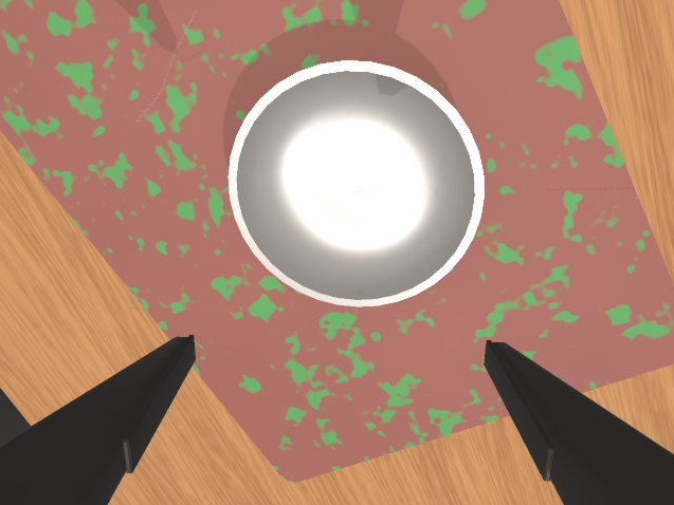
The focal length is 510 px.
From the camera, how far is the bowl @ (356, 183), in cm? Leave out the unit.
18.8
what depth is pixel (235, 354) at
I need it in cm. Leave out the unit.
23.6
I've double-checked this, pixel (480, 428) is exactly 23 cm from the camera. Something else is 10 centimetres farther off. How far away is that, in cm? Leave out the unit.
33
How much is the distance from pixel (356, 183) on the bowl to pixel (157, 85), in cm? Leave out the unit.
8
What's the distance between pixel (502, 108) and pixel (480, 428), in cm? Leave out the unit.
14.2
